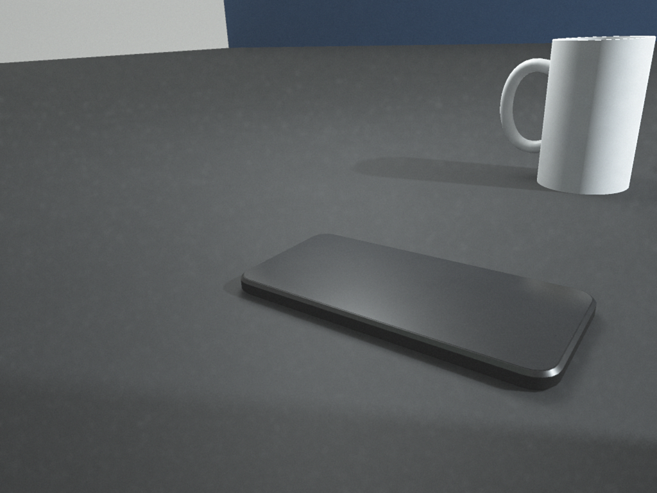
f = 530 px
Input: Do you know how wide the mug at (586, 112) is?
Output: approx. 103 mm
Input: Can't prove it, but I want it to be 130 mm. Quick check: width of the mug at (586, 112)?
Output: approx. 103 mm
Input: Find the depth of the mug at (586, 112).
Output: approx. 373 mm
